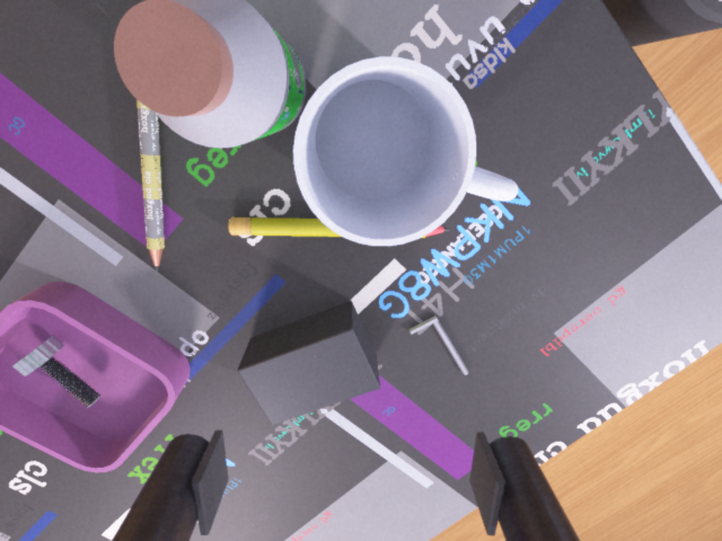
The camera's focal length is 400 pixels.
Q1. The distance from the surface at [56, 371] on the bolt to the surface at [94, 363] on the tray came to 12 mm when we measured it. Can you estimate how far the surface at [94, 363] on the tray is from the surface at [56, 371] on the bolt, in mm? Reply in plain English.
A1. Straight-line distance, the surface at [56, 371] on the bolt to the surface at [94, 363] on the tray: 12 mm.

